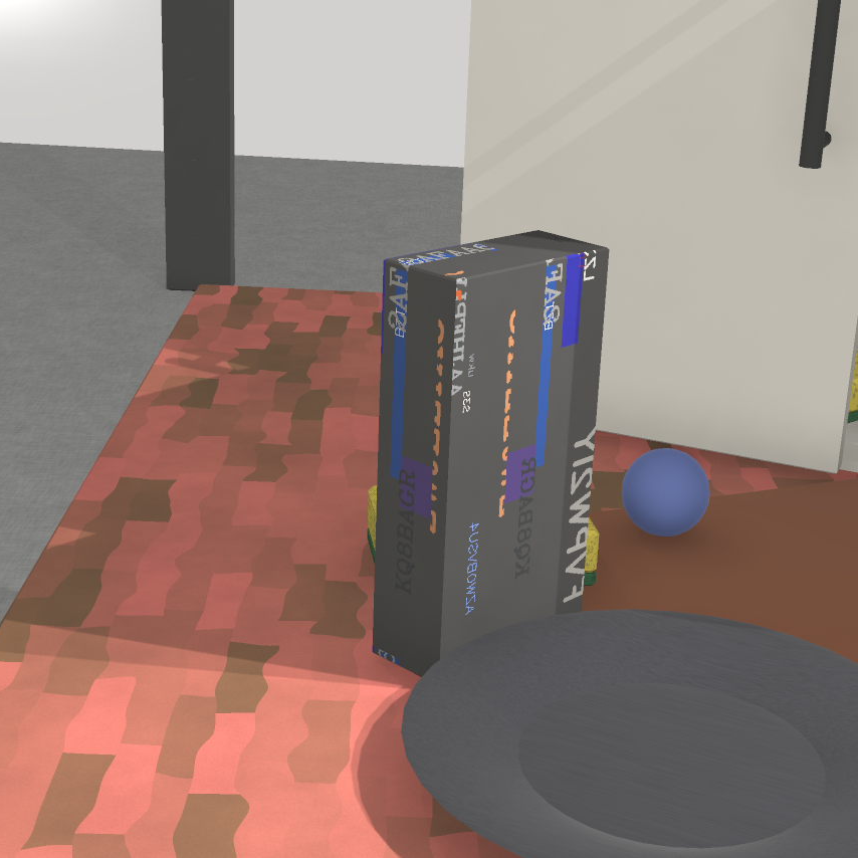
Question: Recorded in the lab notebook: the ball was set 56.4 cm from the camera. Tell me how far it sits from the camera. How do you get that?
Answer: Distance = 56.4 cm (as stated)
Answer: 56.4 cm
